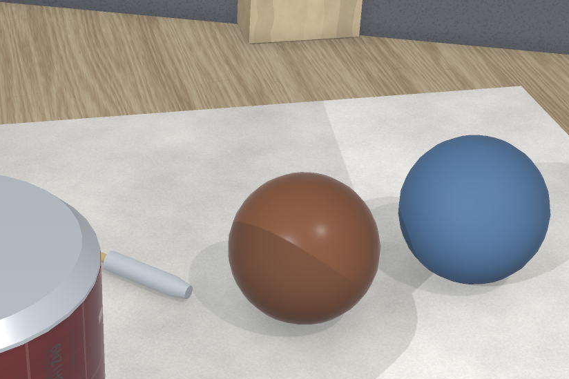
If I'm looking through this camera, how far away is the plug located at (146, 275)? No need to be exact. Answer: About 44 cm
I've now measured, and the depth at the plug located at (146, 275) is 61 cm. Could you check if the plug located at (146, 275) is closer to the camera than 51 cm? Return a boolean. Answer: False
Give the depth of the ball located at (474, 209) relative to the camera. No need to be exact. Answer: About 58 cm
